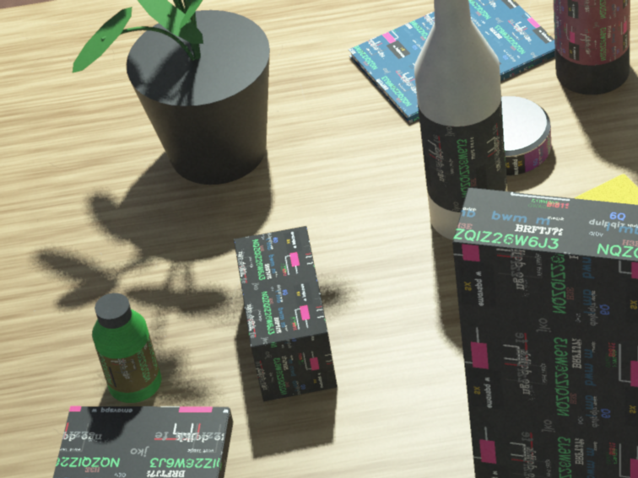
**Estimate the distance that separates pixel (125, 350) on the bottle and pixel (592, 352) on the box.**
It's about 44 cm.

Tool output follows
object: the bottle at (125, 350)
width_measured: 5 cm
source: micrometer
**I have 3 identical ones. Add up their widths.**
That would be 15 cm.

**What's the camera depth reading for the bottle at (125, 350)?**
That's 171 cm.

